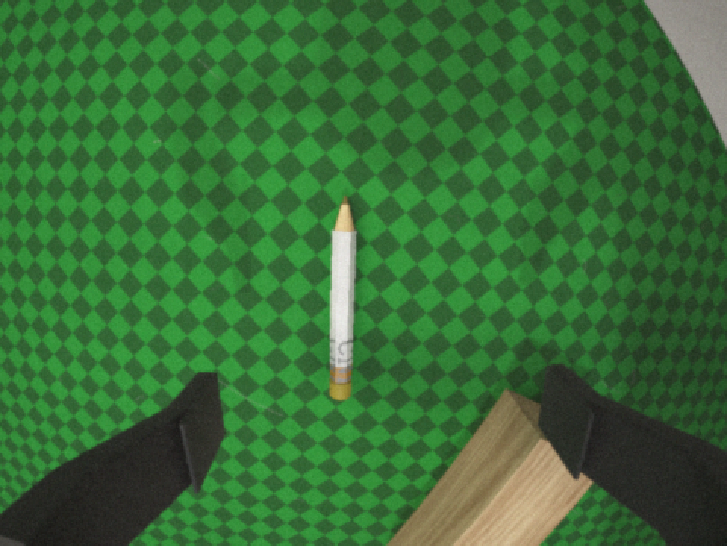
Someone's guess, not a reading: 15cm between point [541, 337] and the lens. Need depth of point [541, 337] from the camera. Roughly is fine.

21cm

